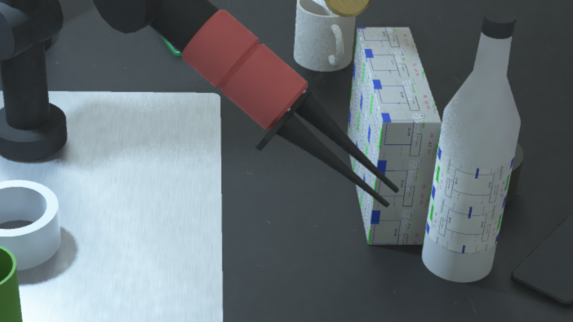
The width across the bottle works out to 0.074 m.
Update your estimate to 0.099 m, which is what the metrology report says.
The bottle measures 0.099 m across.
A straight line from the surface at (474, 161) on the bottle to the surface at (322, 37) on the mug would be 0.618 m long.
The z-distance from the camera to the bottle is 1.484 m.
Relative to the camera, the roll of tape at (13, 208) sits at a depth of 1.696 m.
